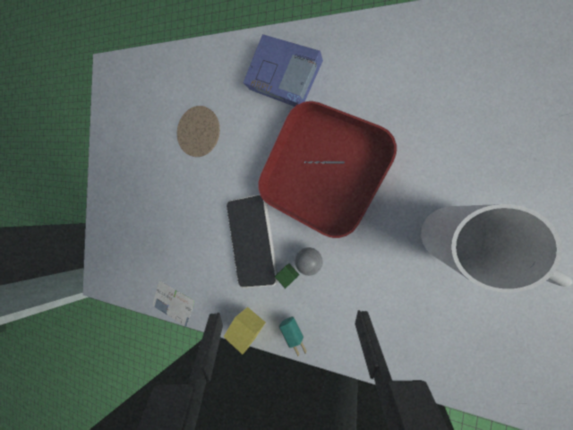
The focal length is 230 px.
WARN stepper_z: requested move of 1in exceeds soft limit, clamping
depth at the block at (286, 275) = 13.3in
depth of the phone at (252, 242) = 14.7in
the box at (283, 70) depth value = 13.1in
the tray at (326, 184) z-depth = 13.3in
